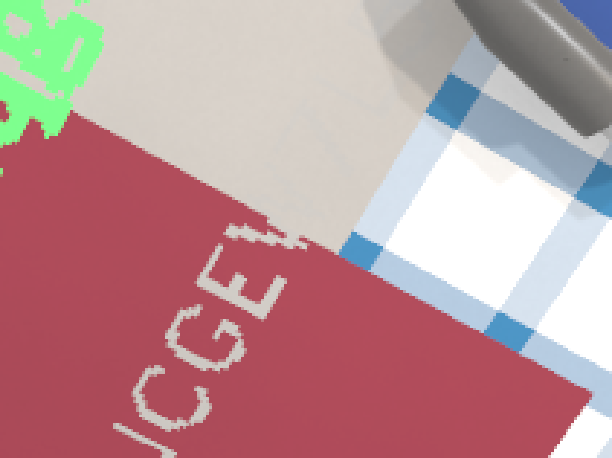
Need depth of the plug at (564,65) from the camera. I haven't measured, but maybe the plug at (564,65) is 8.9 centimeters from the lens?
Approximately 12.7 centimeters.
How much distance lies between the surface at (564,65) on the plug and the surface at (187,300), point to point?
approx 5.4 centimeters
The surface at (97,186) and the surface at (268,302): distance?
~2.6 centimeters
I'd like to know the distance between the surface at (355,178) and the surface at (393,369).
Estimated: 2.6 centimeters.
